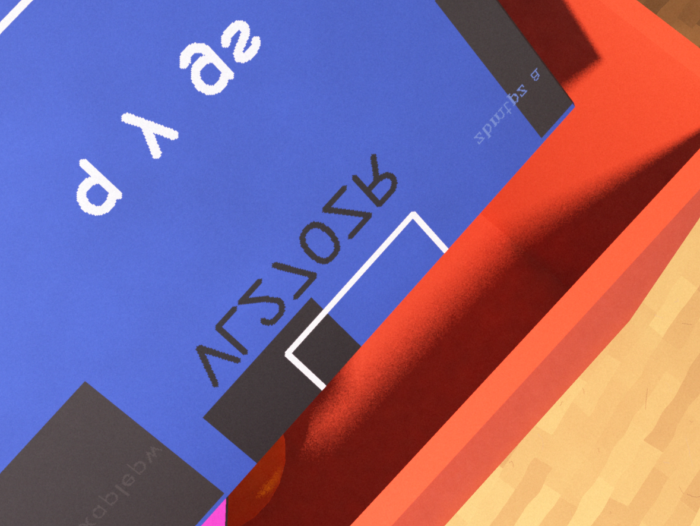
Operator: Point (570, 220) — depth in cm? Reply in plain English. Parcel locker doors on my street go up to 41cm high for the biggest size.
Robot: Roughly 56cm from the viewpoint.
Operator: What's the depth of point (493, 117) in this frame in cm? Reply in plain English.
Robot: Maybe 39cm.
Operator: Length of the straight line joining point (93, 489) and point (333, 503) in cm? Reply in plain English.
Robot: I get 23cm.
